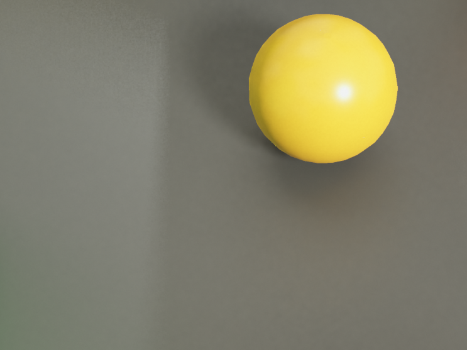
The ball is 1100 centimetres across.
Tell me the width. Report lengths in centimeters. It looks closer to 4.1 centimetres, so I'd double-check that 1100 centimetres.
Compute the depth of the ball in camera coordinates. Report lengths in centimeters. 22.8 centimetres
